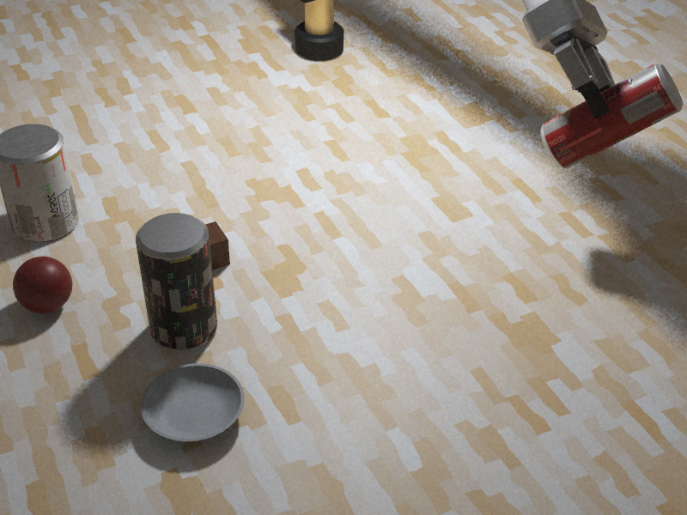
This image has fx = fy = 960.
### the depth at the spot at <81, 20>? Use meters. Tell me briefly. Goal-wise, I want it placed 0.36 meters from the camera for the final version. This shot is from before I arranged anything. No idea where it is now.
Somewhere near 1.462 meters.

